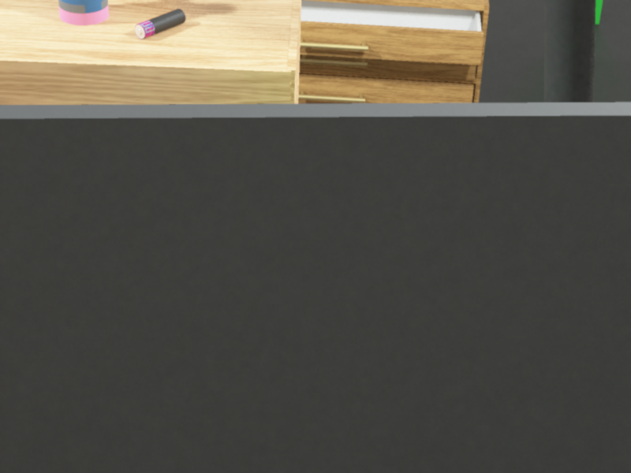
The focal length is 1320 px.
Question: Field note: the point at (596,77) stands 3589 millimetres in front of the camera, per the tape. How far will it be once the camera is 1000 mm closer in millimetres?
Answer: That comes to 2589 mm.

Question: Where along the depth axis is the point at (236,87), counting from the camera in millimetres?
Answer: The camera is 1445 mm from the point at (236,87).

